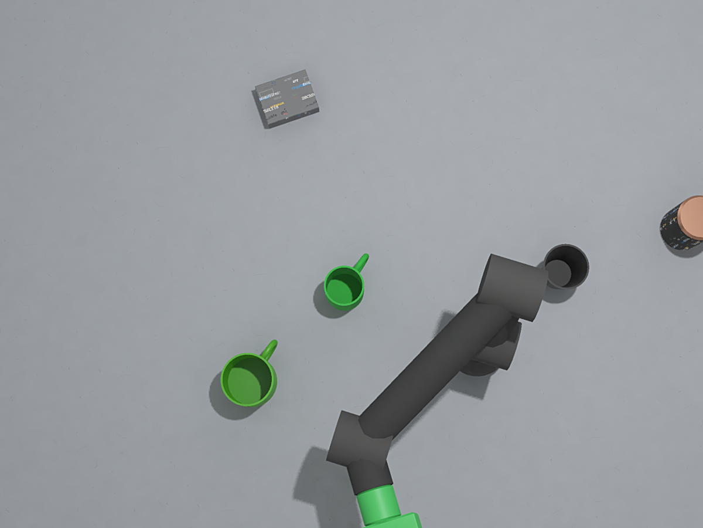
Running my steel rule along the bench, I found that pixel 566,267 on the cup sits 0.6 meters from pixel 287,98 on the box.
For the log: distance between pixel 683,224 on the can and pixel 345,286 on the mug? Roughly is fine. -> 0.6 meters
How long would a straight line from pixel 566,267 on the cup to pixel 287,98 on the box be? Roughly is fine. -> 0.6 meters
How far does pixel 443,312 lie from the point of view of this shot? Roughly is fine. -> 2 meters
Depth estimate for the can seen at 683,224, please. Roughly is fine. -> 1.9 meters
